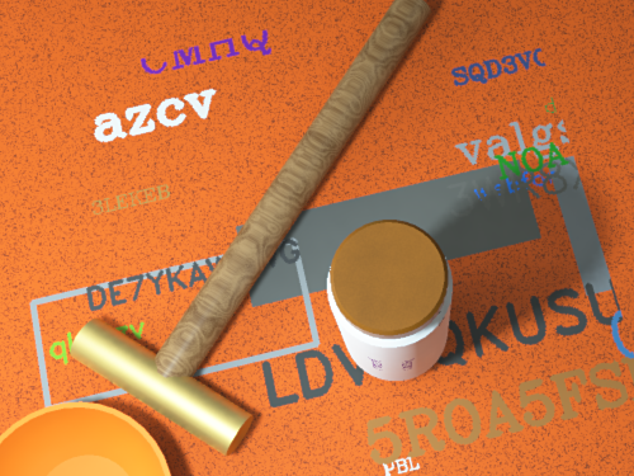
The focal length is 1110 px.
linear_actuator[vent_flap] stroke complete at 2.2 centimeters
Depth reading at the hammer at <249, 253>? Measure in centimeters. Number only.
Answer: 66
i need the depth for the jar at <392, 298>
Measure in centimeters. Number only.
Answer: 52
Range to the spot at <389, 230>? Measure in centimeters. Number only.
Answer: 53
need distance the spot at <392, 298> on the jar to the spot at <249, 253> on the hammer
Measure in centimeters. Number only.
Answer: 16
